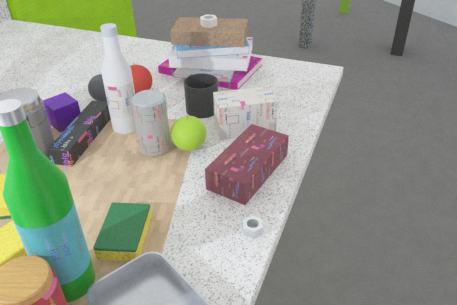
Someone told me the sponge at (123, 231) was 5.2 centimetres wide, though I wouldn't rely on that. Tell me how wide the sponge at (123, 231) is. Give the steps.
Distance ≈ 71.5 cm
Edges: (102, 225), (144, 238)
Apparent span = √((144 - 102)² + (238 - 225)²) = 44 px
Focal length ≈ 450 px
Actual span = distance · apparent span / focal length = 71.5 · 44 / 450 = 7.0 cm
